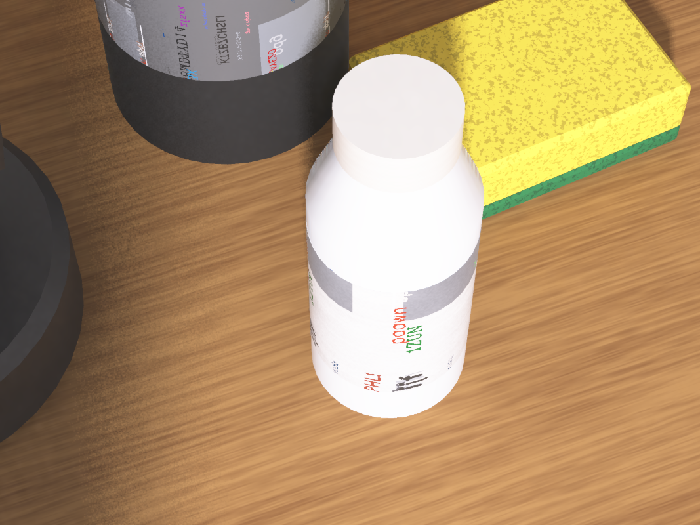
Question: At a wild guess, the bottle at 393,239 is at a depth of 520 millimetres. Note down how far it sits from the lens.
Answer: 372 millimetres.

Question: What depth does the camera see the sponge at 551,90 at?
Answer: 471 millimetres.

